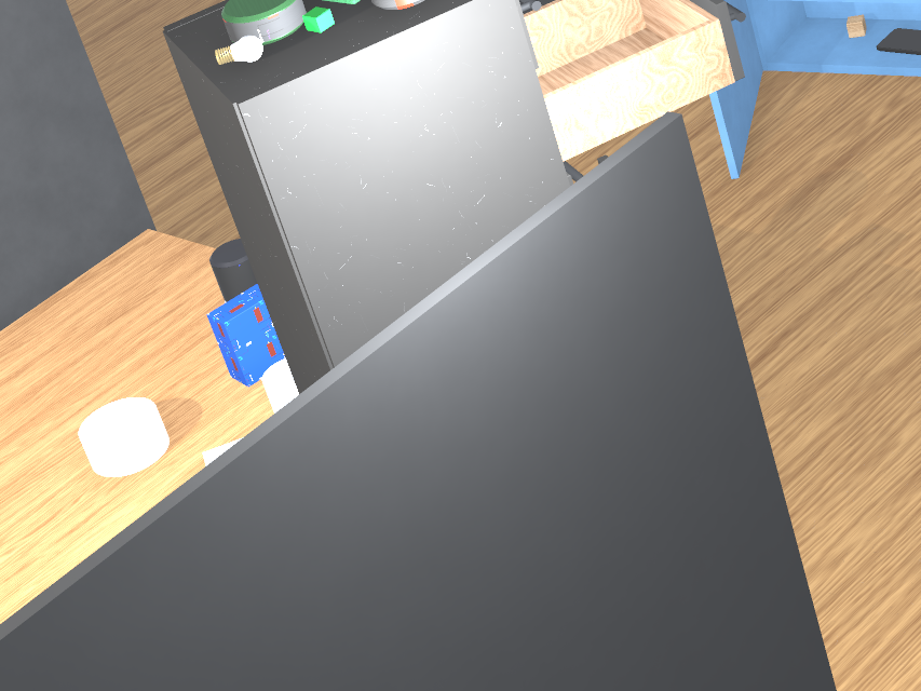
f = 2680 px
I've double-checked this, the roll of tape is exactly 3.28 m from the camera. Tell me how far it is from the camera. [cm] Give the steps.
Depth = 328.0 cm (your figure)
So the depth is 328.0 cm.
